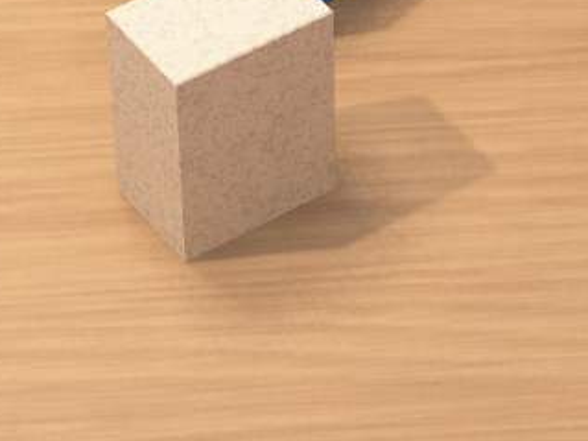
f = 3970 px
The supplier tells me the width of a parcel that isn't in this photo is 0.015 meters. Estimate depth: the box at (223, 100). Depth: 1.46 meters.
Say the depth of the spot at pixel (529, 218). It's roughly 1.52 meters from the lens.
